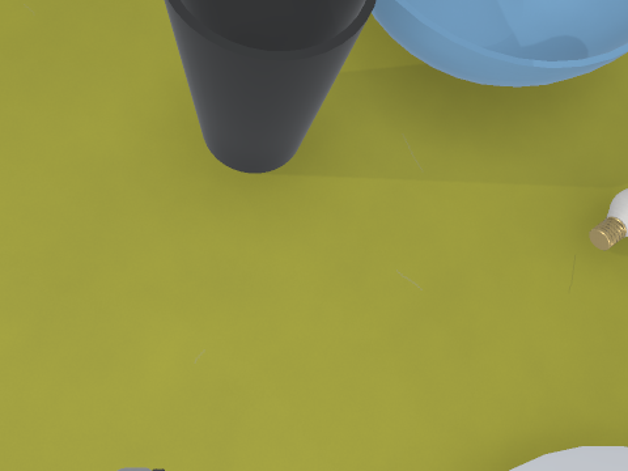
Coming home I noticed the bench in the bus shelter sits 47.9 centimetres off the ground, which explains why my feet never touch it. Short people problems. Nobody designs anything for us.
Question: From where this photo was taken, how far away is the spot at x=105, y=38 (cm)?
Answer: about 28.8 centimetres

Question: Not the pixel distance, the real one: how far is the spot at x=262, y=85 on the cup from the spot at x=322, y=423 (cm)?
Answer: about 13.9 centimetres

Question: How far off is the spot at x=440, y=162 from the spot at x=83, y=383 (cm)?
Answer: about 18.2 centimetres

